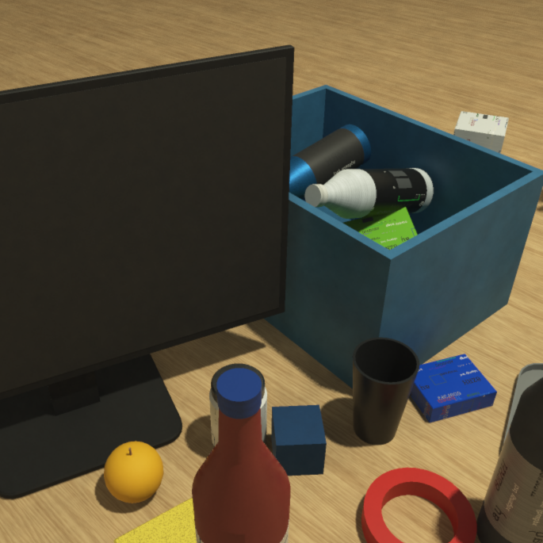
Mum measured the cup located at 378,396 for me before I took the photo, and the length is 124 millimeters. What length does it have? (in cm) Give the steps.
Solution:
Actual size = 12.4 cm, as given
So the length is 12.4 cm.
